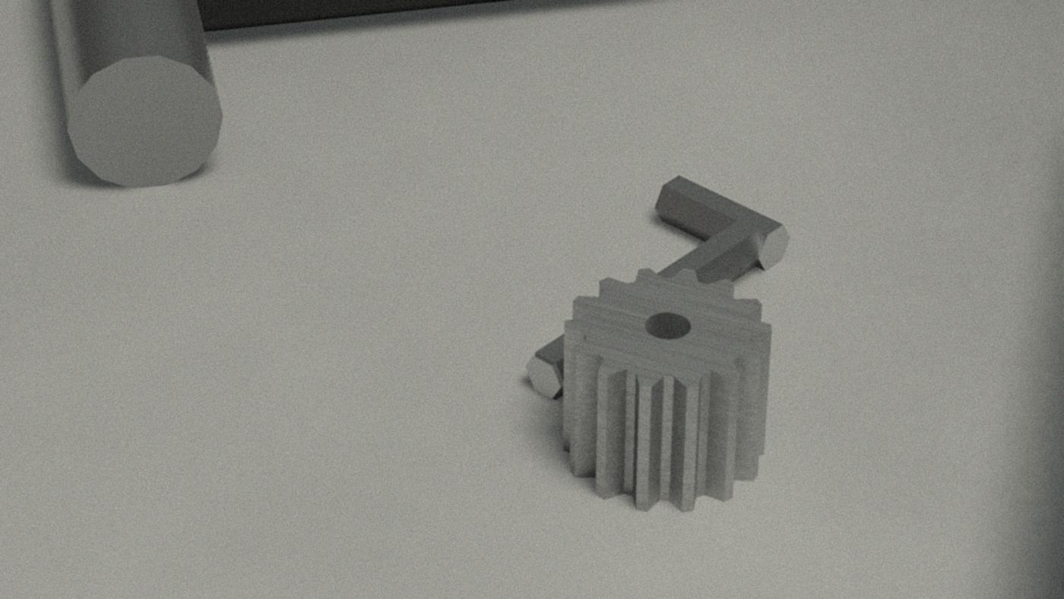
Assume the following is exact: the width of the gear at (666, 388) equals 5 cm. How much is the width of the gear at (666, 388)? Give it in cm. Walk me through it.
True size = 5.0 cm (as stated)
No estimate is needed, so the answer is 5.0 cm.
